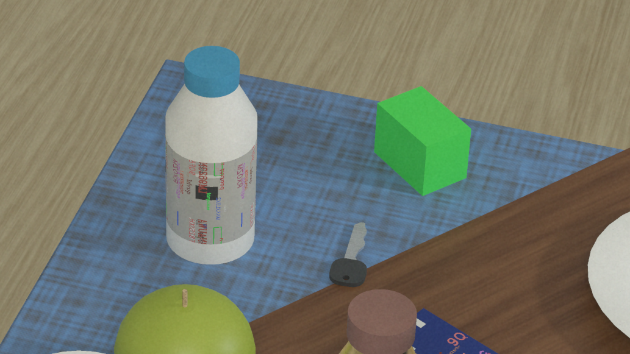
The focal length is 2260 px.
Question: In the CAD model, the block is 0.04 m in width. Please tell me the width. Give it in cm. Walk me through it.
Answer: True span ≈ 4.0 cm (your figure)
Answer: 4.0 cm
